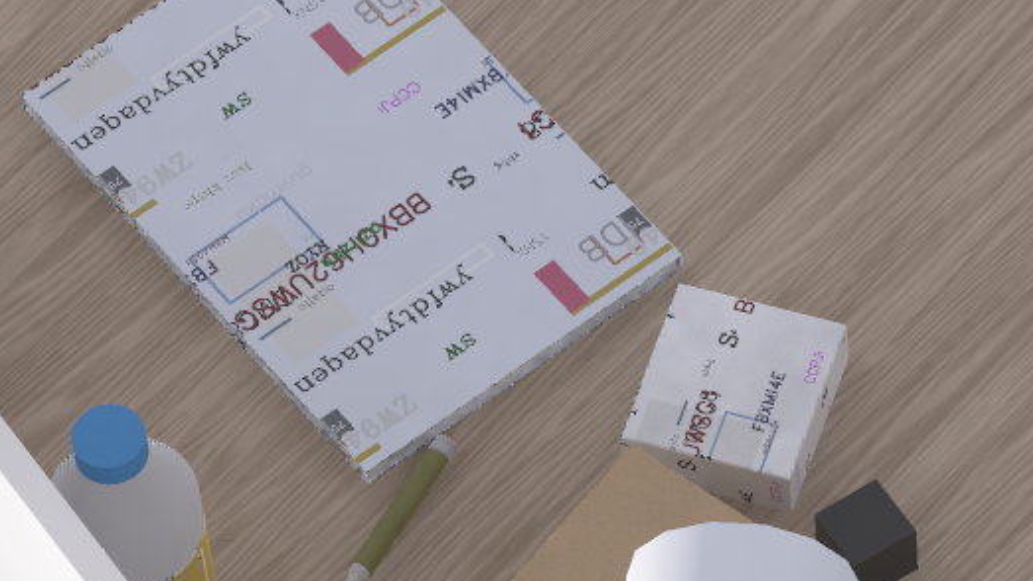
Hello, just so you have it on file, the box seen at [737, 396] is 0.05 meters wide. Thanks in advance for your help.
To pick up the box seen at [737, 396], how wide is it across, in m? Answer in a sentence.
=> Edge to edge, the box seen at [737, 396] spans 0.05 meters.
